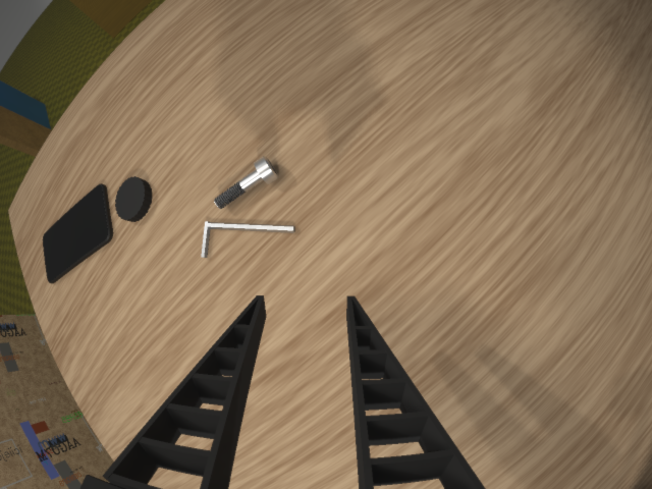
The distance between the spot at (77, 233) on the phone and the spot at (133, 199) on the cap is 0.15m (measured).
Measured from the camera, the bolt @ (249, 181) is 0.344m away.
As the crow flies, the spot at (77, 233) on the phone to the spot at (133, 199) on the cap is 0.15m.
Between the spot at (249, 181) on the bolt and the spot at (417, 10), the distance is 0.344m.
